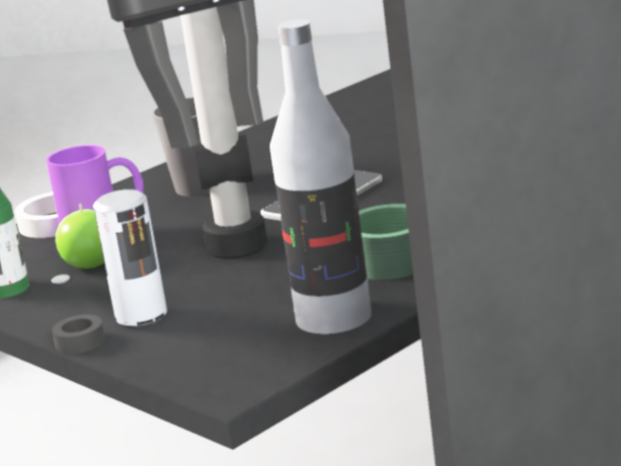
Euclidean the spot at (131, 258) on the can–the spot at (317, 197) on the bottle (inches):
8
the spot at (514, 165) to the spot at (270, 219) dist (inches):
28
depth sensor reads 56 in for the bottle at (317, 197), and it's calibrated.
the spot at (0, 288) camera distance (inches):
65
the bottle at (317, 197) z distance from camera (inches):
56
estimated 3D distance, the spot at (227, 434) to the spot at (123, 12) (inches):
17
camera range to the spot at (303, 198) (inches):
56
